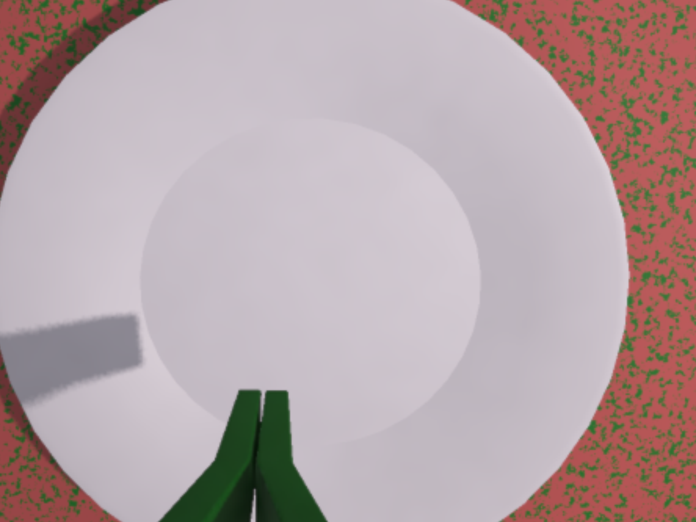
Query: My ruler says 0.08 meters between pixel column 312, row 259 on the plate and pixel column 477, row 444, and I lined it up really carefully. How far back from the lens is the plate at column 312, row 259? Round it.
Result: 0.23 meters
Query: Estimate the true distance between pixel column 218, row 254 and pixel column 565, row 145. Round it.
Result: 0.11 meters
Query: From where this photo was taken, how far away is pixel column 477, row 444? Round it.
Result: 0.24 meters
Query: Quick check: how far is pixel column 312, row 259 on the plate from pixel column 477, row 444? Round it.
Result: 0.08 meters
